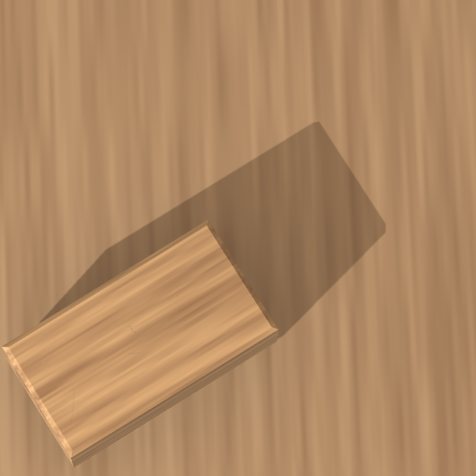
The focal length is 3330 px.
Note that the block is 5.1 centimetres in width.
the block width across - 5.1 centimetres
